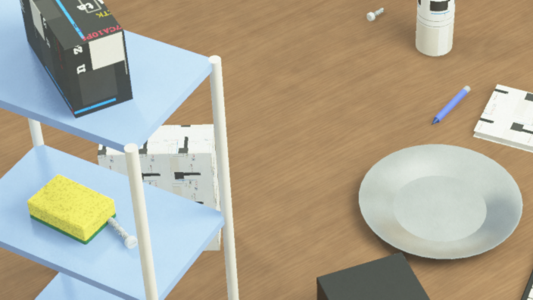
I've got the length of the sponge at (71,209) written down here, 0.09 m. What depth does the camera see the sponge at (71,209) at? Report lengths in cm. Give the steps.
Actual size = 9.0 cm (given)
Edge pixels: (38, 191), (105, 225)
Size in pixels = sqrt((105 - 38)**2 + (225 - 191)**2) = 75 px
Focal length ~ 1250 px
Distance from the camera = focal length * actual size / size in pixels = 1250 * 9.0 / 75 = 150.0 cm
